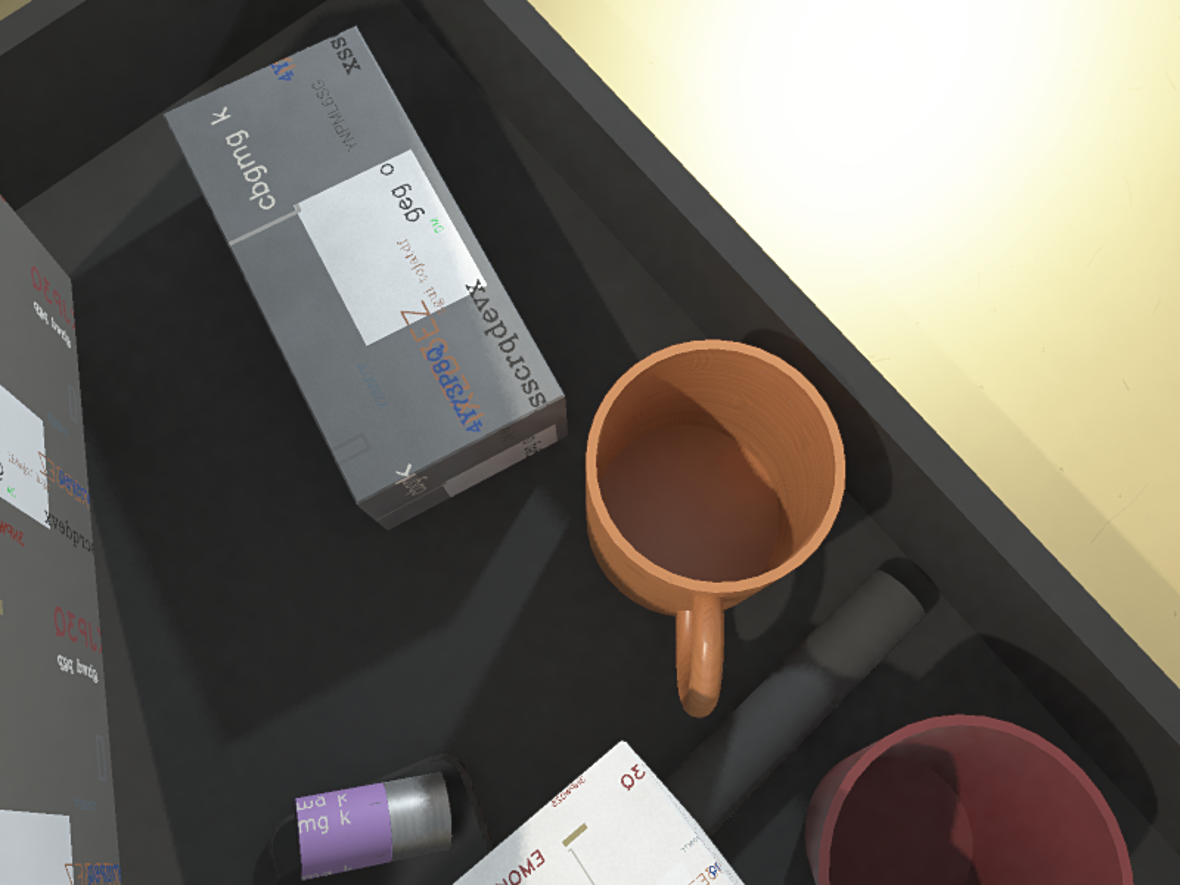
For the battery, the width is 2.5 cm.
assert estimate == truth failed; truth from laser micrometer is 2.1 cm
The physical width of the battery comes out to 2.1 cm.
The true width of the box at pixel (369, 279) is 6.7 cm.
